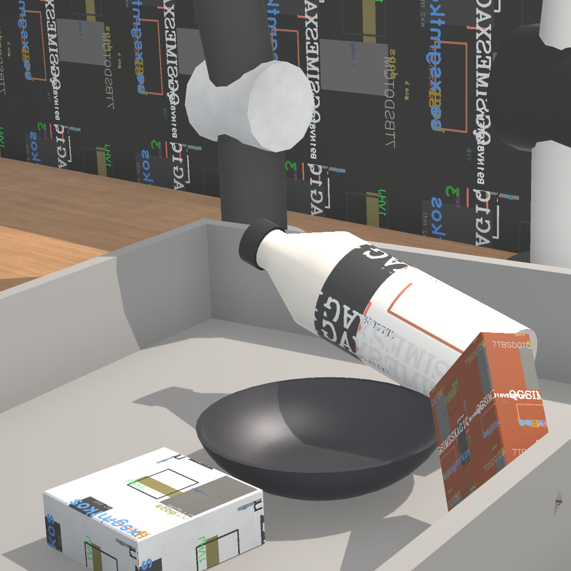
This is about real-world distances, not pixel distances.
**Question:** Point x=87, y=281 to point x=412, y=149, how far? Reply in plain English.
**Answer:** Somewhere around 41.8 centimeters.

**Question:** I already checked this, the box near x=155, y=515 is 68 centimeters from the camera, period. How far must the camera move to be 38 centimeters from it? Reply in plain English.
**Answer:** Going by the figure you gave, it's 30 centimeters.

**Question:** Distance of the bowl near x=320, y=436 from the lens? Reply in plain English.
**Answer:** 82.5 centimeters.

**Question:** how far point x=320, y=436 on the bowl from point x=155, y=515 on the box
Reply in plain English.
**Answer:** It comes to 16.8 centimeters.

